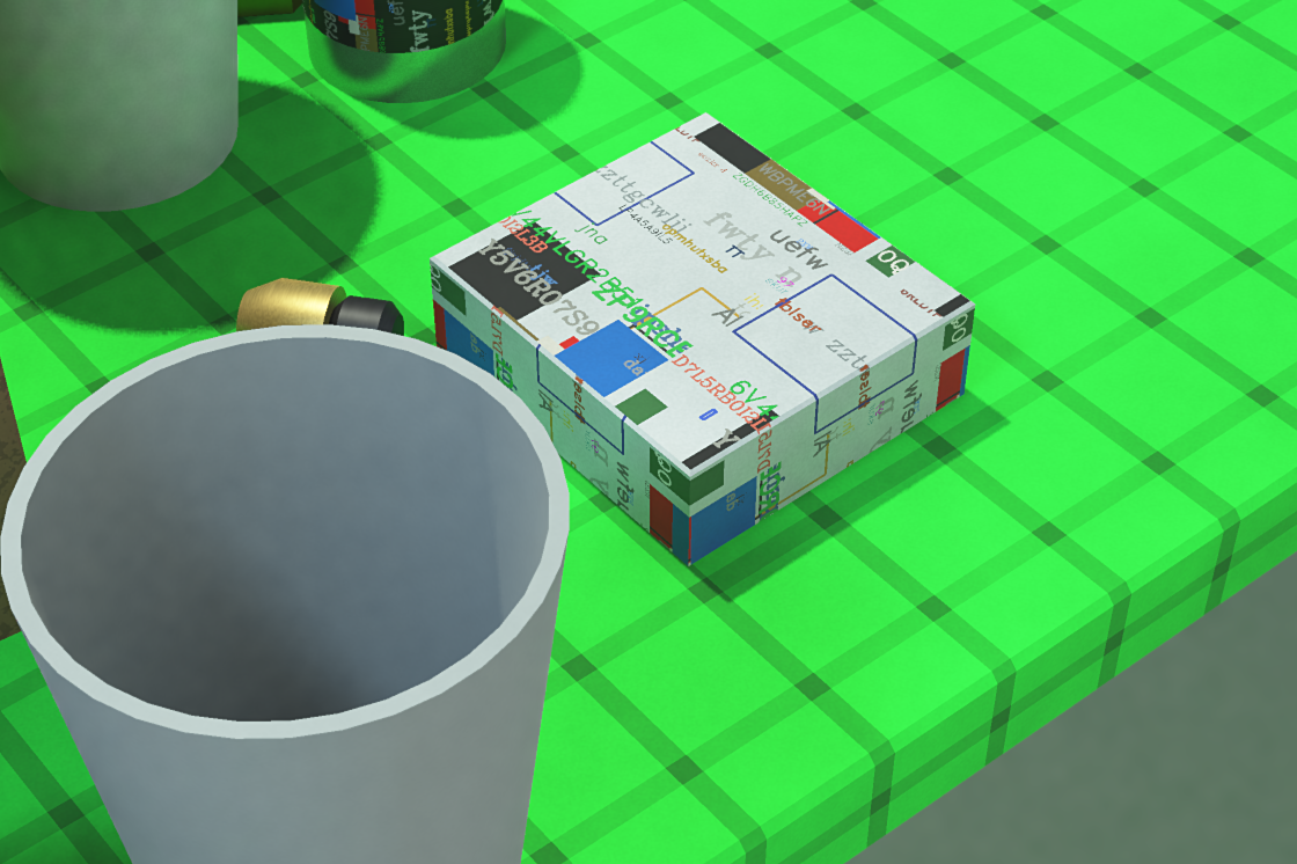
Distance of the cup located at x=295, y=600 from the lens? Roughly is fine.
44cm
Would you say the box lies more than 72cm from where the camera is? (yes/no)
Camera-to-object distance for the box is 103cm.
Yes
